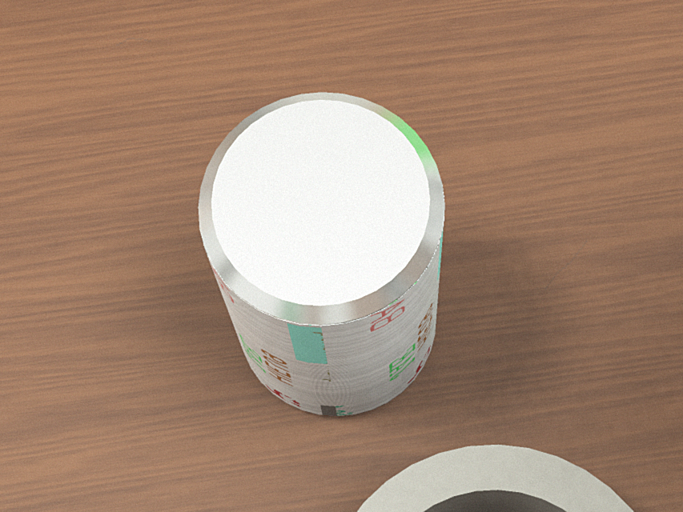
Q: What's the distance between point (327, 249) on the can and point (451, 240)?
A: 0.135 m.
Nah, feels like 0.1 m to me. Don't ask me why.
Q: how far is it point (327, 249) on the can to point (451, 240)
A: 0.135 m.
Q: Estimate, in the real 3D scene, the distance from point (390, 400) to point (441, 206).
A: 0.118 m.
